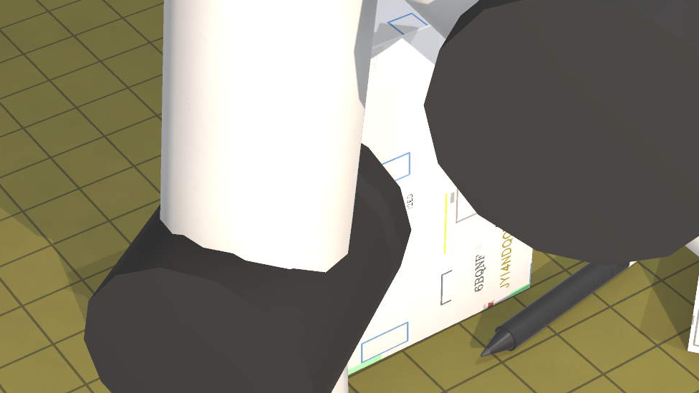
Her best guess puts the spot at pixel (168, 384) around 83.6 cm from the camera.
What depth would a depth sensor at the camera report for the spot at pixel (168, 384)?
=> roughly 72.3 cm
